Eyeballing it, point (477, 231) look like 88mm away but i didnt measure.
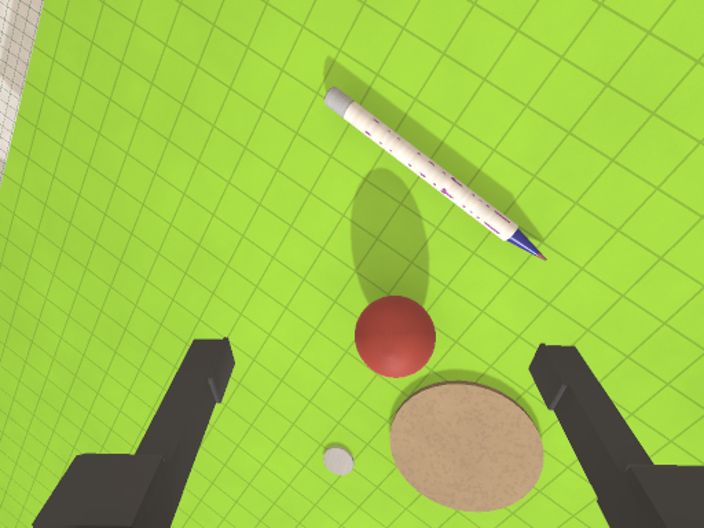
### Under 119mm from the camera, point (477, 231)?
no

